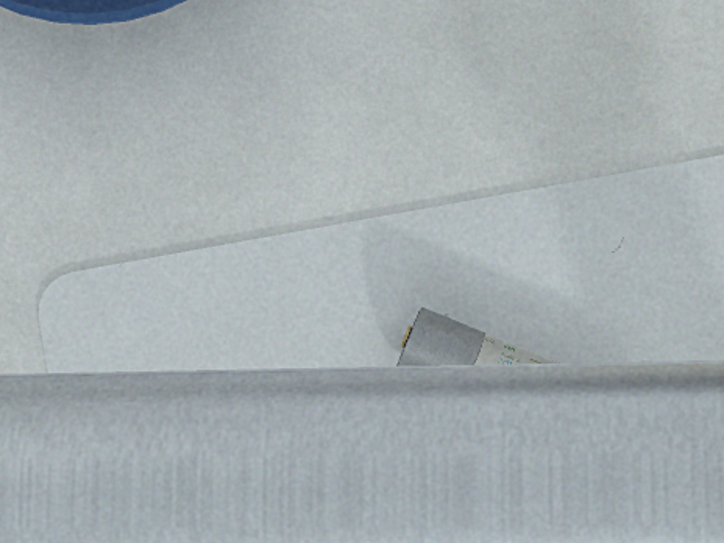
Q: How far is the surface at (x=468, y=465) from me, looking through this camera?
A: about 31 cm
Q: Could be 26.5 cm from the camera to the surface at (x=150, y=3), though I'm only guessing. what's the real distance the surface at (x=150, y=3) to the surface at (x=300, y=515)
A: about 39.2 cm
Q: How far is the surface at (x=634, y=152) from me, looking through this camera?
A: about 72.1 cm
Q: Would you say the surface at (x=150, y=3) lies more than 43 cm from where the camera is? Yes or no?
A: yes
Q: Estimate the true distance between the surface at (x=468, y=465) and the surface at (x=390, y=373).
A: about 2.2 cm
